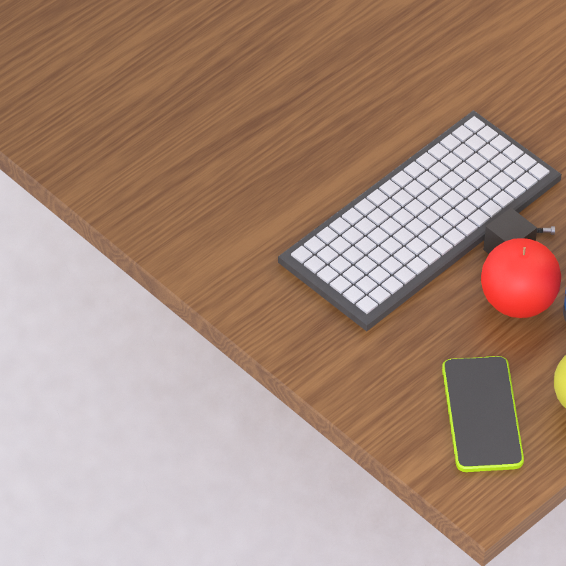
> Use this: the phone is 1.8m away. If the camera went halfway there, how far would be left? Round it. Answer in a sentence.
Going by the figure you gave, it's 0.9m.
